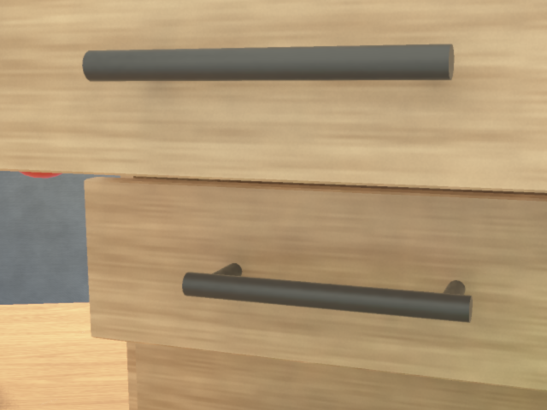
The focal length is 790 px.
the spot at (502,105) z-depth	26.2 cm
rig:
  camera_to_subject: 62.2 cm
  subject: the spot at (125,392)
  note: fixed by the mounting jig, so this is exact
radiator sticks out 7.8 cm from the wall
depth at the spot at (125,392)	62.2 cm
